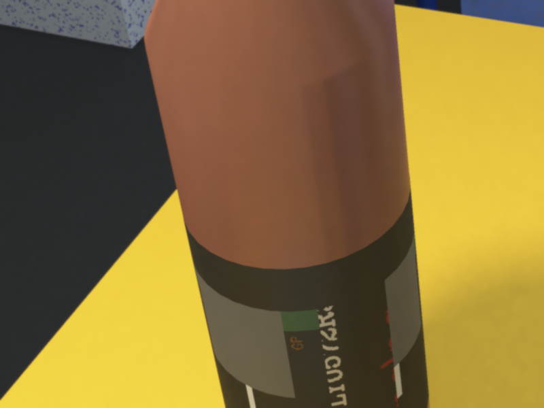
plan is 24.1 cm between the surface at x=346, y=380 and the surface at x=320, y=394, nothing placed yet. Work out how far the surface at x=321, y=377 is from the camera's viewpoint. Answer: Maybe 54.2 cm.
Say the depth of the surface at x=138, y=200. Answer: The surface at x=138, y=200 sits about 210 cm away.
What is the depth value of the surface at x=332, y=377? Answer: Roughly 54.3 cm from the viewpoint.
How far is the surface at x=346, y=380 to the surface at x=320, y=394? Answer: Approximately 1.2 cm.
